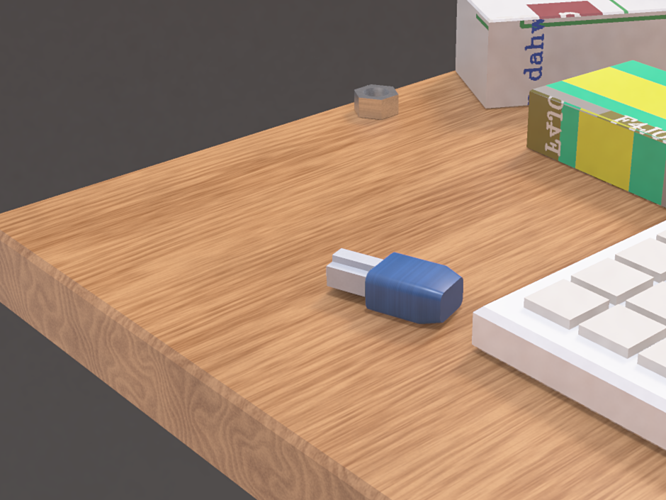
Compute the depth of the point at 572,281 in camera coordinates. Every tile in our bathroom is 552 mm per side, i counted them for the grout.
The camera depth at the point at 572,281 is 354 mm.
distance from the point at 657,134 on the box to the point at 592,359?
Measured in 3D, the distance from the point at 657,134 on the box to the point at 592,359 is 132 mm.
